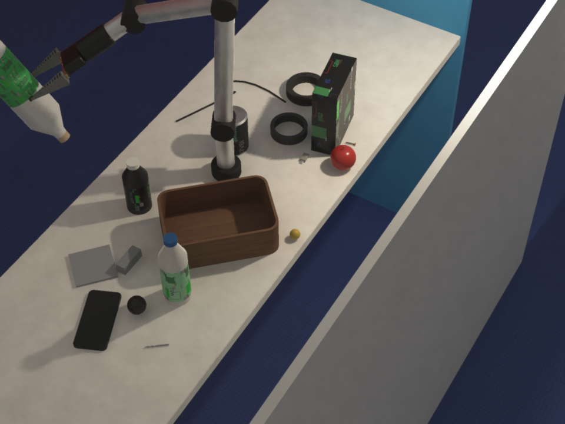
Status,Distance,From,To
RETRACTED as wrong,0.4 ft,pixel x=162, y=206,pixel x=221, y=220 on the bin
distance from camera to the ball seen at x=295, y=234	8.2 ft
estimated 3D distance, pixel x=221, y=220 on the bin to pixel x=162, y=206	0.5 ft
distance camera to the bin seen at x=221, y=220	8.4 ft
